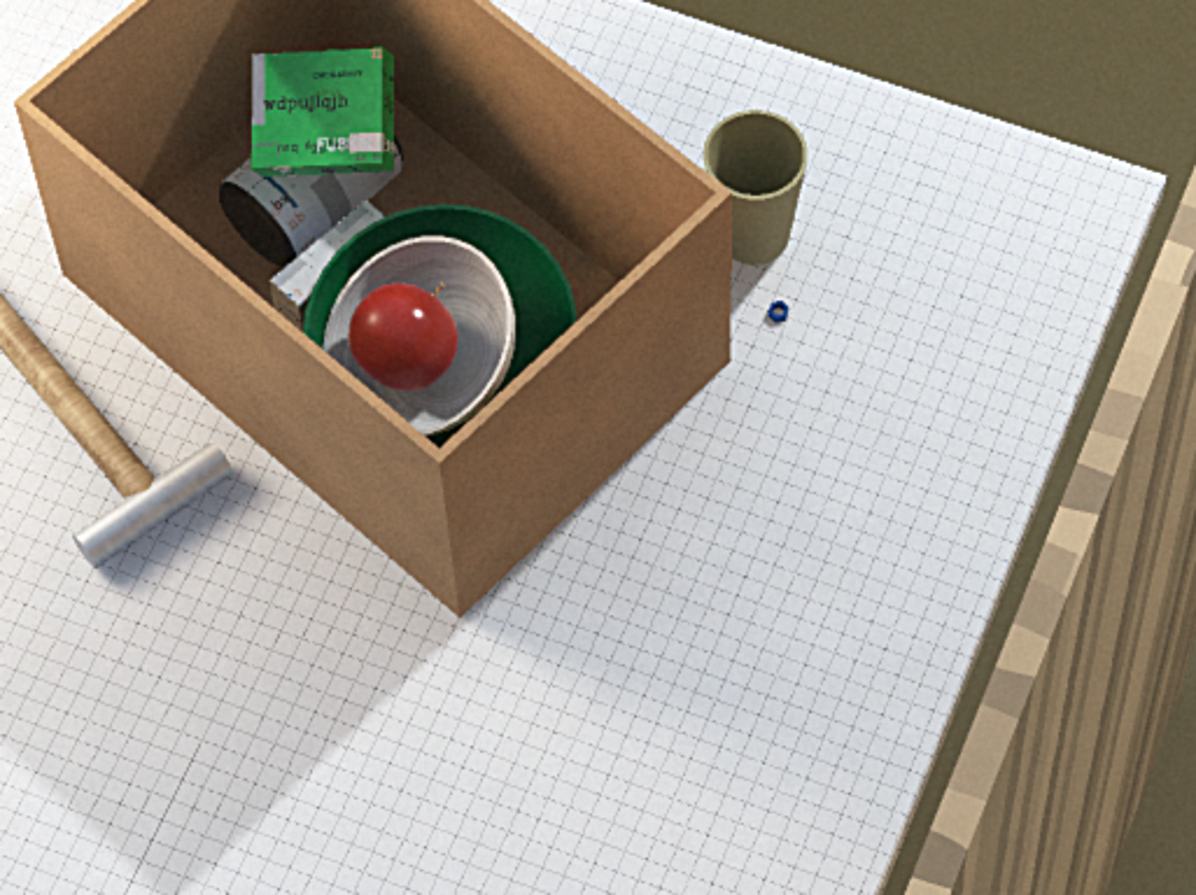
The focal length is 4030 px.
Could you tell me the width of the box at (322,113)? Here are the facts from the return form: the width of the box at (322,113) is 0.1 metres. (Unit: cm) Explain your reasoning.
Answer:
Physical size: about 10.0 cm (given)
There's nothing to calculate: the width is 10.0 cm.
